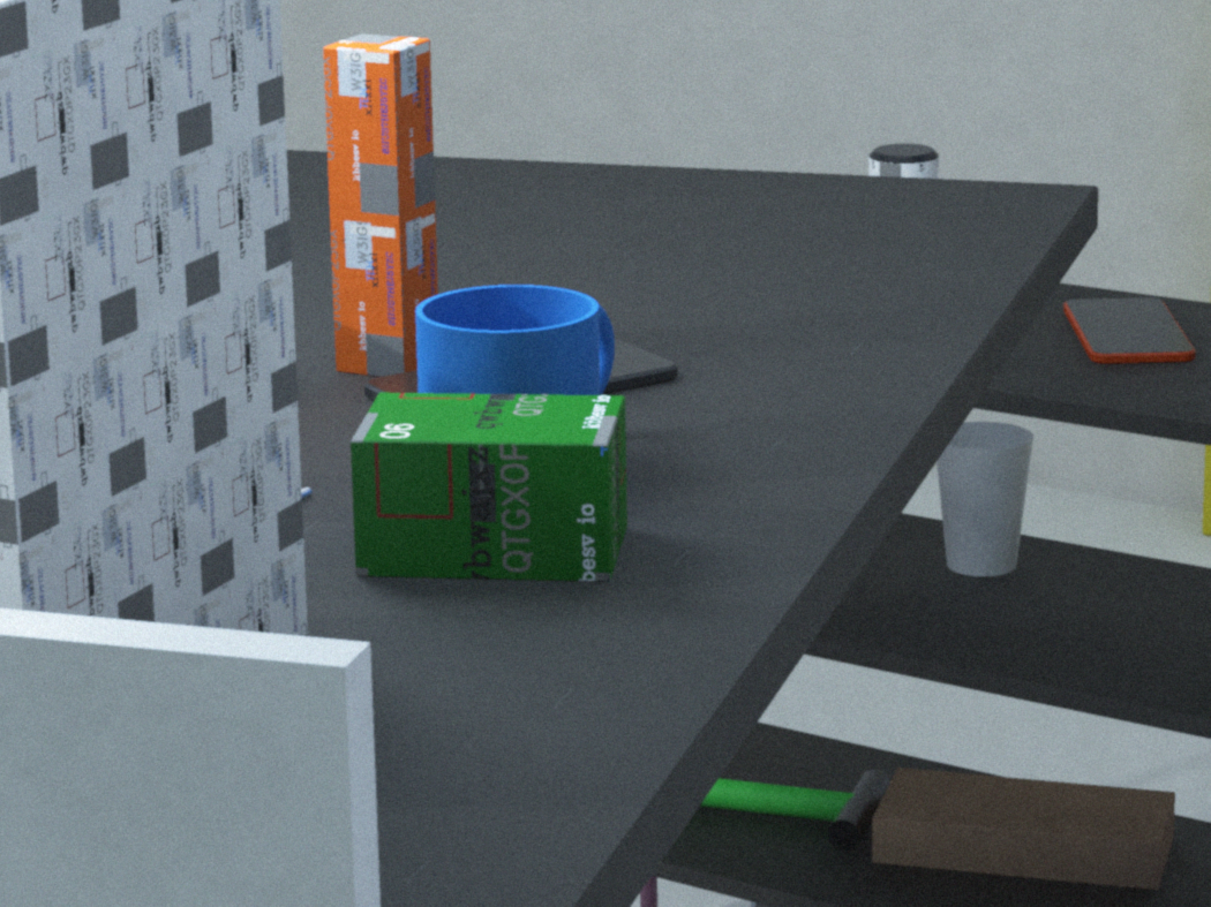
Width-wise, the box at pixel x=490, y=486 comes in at 0.4 ft.
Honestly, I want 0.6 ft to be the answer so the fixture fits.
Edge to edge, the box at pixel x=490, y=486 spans 0.4 ft.
